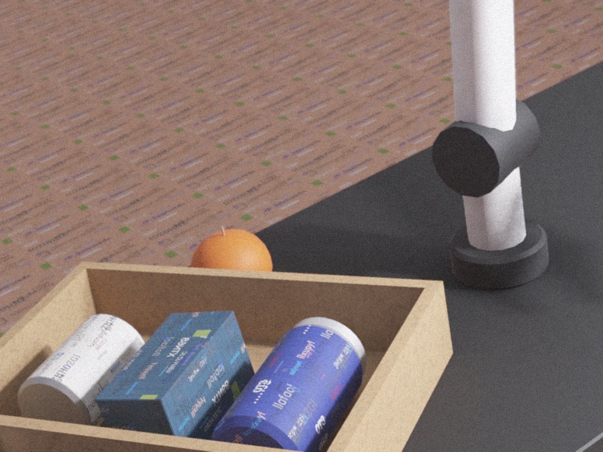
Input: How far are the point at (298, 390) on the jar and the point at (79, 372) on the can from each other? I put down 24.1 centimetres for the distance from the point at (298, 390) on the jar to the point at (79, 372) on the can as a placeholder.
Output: 21 centimetres
